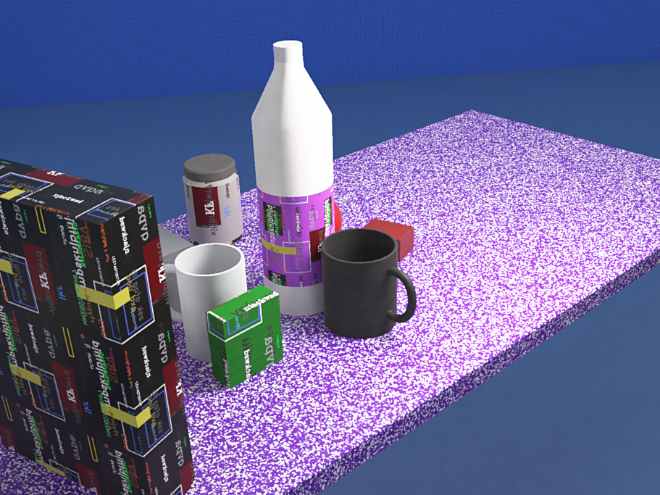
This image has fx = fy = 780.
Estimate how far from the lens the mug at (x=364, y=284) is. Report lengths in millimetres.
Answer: Maybe 851 mm.
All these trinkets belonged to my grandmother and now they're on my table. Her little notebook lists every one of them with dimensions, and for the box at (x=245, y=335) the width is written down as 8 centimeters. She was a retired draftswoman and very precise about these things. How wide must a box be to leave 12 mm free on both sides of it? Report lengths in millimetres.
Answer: That would be 104 mm.
